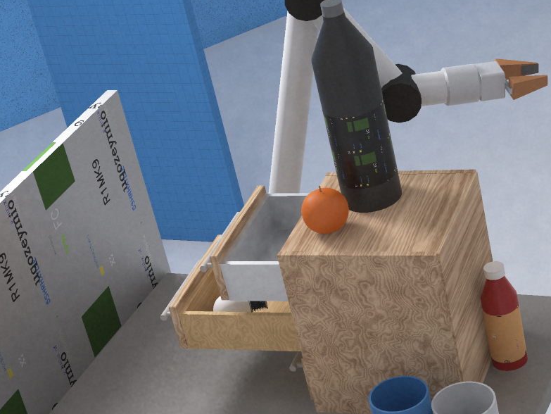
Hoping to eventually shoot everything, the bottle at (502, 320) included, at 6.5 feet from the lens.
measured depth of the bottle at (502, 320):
7.6 feet
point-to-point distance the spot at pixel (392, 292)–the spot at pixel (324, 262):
0.3 feet
